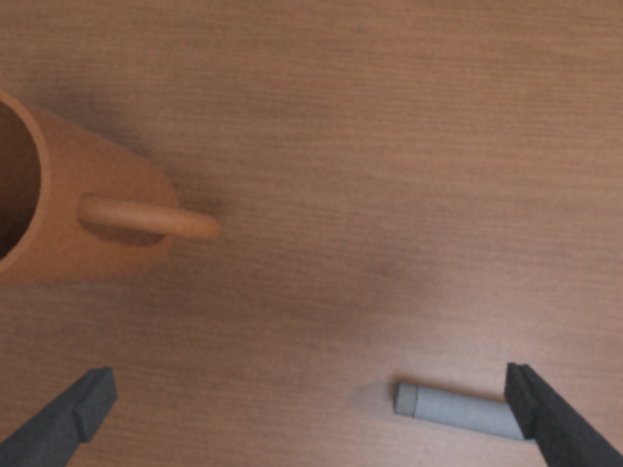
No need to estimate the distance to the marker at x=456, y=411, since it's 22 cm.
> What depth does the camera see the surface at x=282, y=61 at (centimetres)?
25 cm.
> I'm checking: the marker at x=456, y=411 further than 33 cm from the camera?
No.
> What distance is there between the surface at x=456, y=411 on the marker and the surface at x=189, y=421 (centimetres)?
13 cm.
